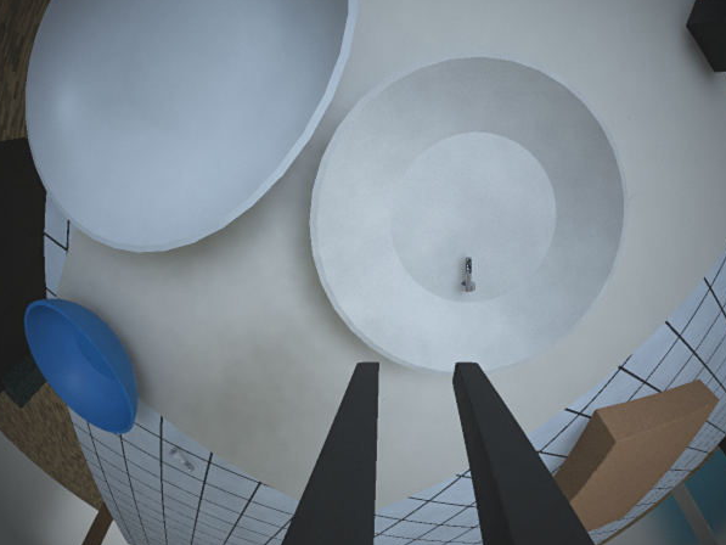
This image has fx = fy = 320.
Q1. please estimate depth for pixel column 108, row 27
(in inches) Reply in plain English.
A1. 4 inches from the camera.

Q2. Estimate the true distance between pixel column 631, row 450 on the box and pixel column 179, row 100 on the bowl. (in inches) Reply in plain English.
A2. It comes to 15.5 inches.

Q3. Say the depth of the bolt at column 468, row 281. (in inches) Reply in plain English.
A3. Around 6 inches.

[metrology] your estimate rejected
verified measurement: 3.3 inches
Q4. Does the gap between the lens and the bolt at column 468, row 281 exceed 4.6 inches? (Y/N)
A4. N

